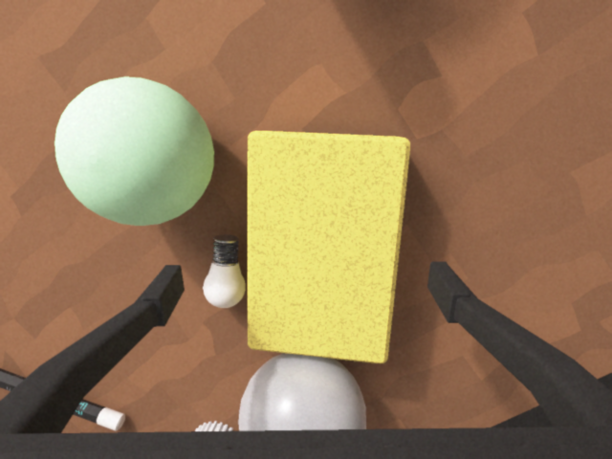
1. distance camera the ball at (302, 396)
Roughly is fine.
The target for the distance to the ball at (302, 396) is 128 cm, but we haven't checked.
I'd estimate 18 cm.
